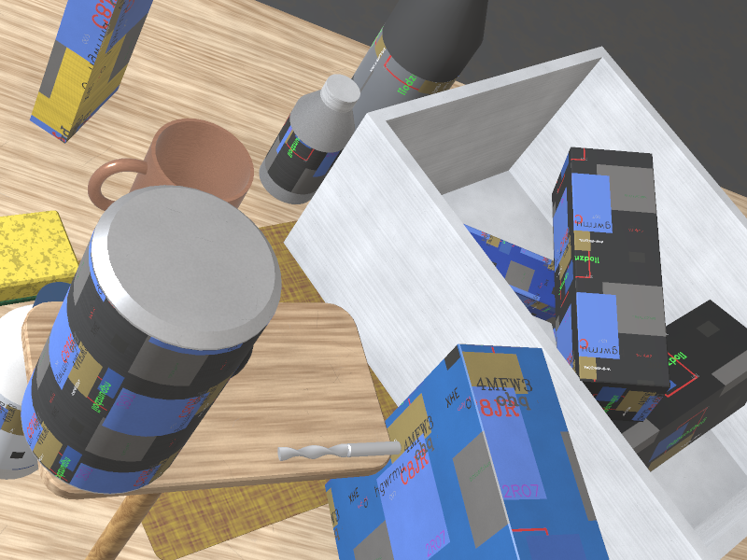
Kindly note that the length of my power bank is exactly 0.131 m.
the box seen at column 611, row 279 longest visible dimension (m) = 0.207
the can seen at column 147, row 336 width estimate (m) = 0.063
